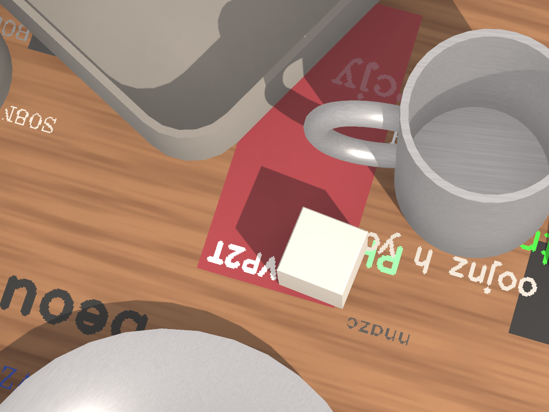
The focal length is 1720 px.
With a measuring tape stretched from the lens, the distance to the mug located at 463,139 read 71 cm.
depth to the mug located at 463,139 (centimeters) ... 71
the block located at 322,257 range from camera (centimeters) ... 67.5
